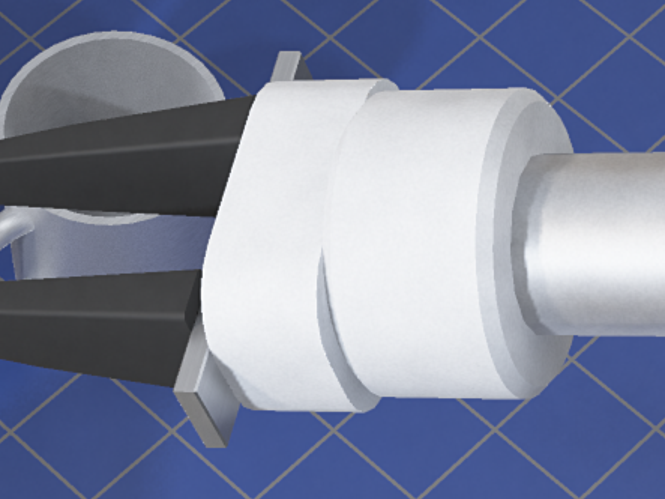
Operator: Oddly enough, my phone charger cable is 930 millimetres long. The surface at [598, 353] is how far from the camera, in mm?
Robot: 1094 millimetres
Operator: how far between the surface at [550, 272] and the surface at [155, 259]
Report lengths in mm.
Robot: 341 millimetres
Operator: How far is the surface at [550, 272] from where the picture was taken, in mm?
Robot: 724 millimetres
